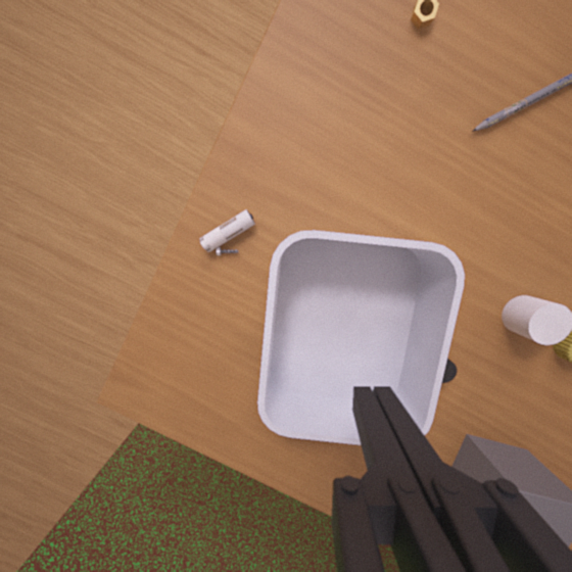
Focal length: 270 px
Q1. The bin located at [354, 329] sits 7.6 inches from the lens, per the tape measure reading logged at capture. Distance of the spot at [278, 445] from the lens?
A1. 8.5 inches.

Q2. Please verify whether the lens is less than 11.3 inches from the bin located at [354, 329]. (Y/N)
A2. Y.

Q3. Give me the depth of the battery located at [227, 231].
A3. 6.9 inches.

